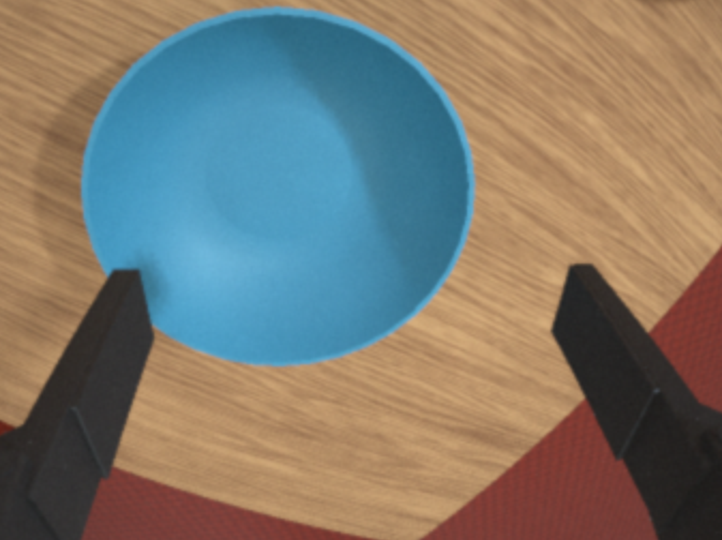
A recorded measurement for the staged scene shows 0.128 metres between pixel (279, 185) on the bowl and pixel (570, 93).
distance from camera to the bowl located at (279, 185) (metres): 0.209
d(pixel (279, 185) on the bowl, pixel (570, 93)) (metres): 0.128
